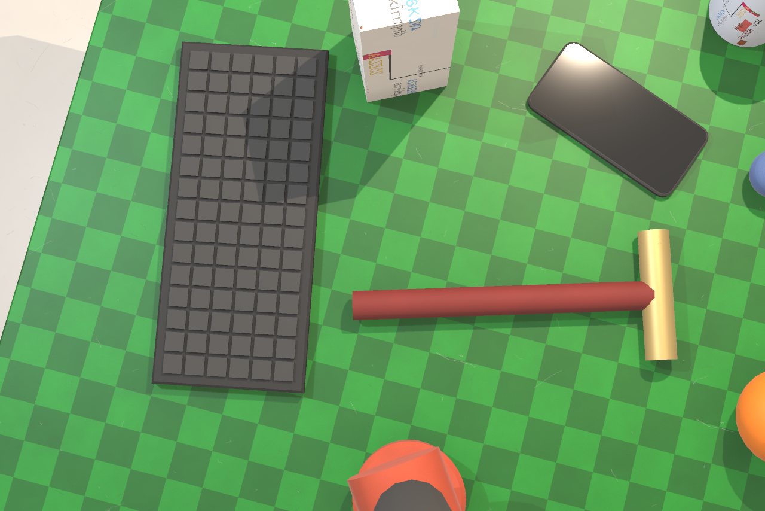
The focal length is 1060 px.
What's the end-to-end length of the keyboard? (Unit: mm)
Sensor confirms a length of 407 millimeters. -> 407 millimeters
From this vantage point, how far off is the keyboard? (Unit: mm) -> 1247 millimeters
